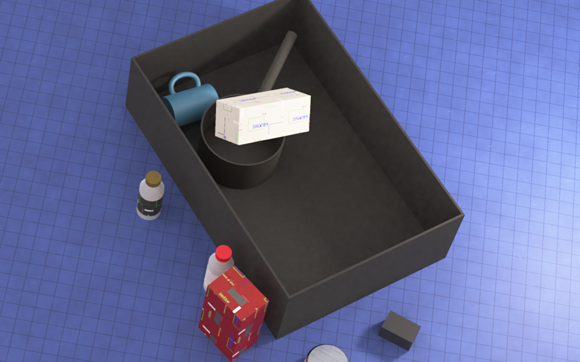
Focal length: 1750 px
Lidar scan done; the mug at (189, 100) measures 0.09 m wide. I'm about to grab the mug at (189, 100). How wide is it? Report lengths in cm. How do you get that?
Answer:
True size ≈ 9.0 cm (from the question)
So the width is 9.0 cm.
